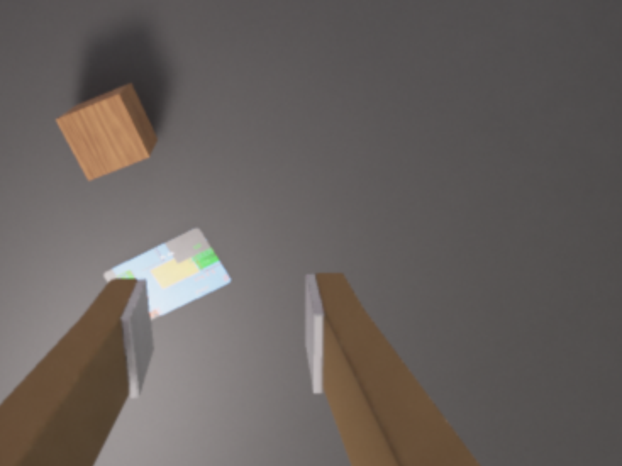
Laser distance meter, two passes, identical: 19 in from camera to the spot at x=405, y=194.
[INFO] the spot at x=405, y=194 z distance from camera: 19 in.
